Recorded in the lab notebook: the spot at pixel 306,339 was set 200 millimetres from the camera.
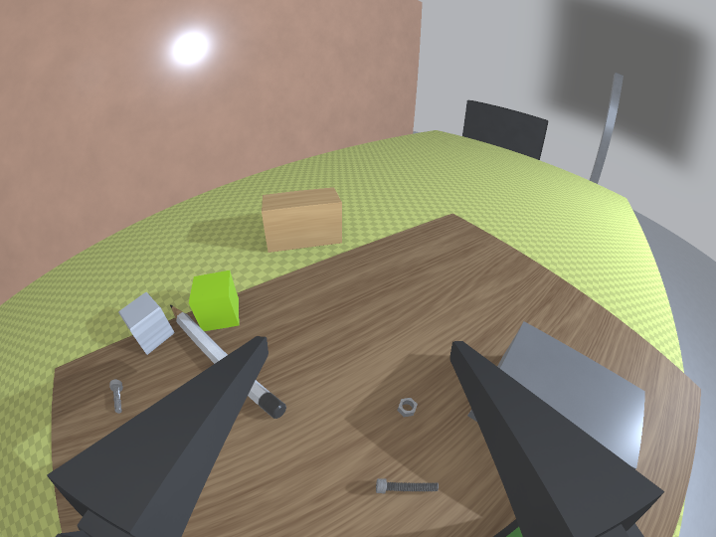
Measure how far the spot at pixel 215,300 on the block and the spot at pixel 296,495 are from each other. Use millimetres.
approximately 137 millimetres
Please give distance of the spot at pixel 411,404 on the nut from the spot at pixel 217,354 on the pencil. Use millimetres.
approximately 128 millimetres
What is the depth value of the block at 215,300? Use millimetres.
approximately 186 millimetres
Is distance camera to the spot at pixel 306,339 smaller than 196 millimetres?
no
